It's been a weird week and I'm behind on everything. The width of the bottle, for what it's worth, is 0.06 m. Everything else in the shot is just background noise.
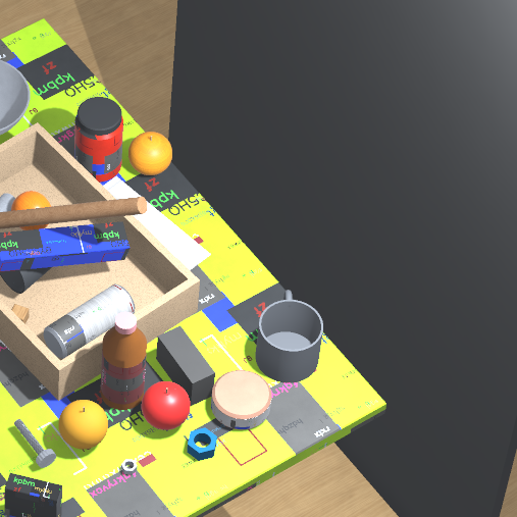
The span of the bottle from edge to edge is 0.06 m.
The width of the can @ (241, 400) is 0.08 m.
